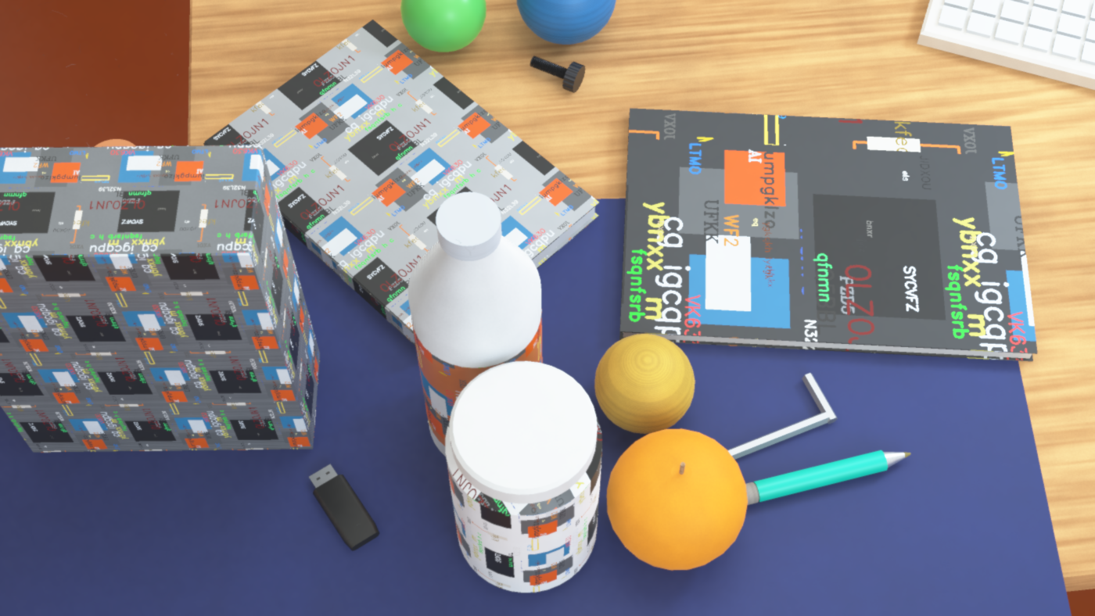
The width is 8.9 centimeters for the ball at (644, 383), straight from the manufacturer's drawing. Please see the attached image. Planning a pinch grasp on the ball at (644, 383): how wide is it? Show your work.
True size = 8.9 cm (from the question)
So the width is 8.9 cm.
